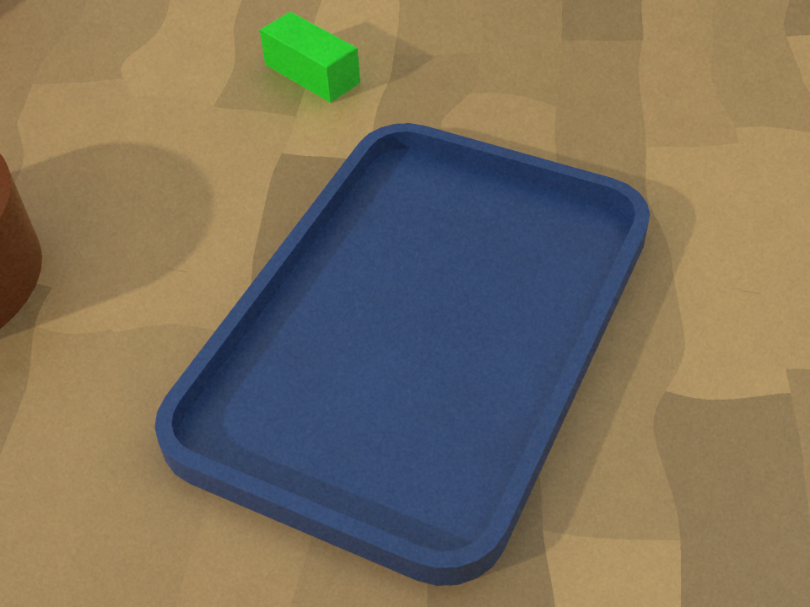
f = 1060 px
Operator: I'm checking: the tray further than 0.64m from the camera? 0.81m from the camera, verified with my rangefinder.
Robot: Yep
